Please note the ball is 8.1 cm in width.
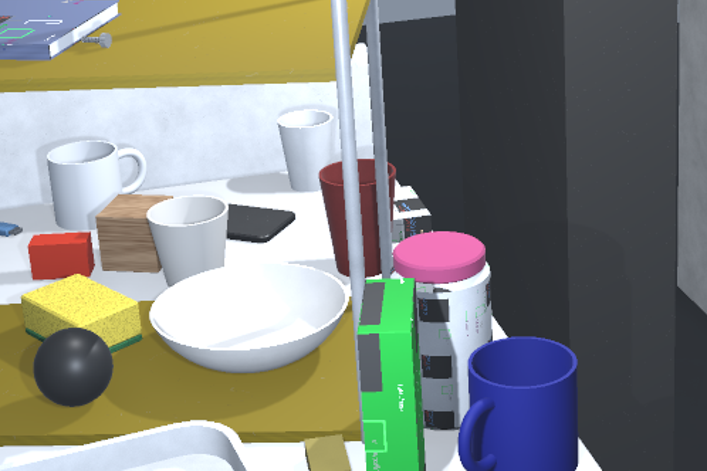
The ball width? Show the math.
Real size = 8.1 cm (as stated)
There's nothing to calculate: the width is 8.1 cm.
